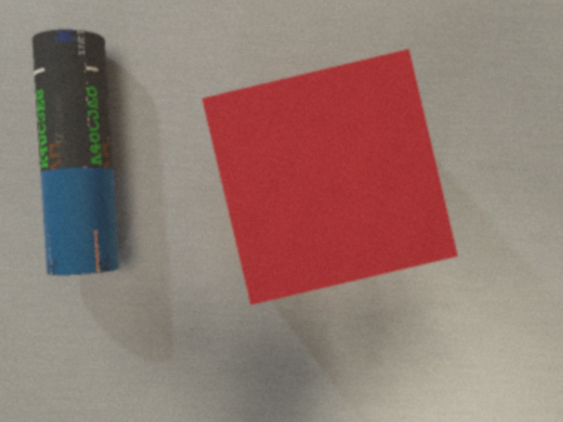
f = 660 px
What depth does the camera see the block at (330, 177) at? 0.158 m
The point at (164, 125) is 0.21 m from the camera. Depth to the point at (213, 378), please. 0.209 m
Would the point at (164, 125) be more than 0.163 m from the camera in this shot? yes
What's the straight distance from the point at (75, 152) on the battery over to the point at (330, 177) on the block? 0.077 m
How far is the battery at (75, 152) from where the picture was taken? 0.189 m
